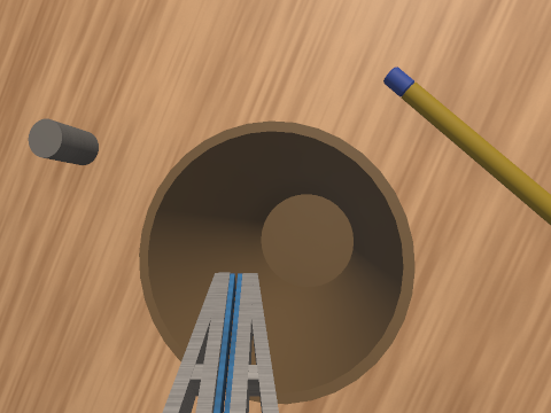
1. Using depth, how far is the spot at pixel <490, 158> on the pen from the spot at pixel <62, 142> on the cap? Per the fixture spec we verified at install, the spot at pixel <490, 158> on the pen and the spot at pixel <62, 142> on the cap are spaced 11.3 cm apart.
11.3 cm
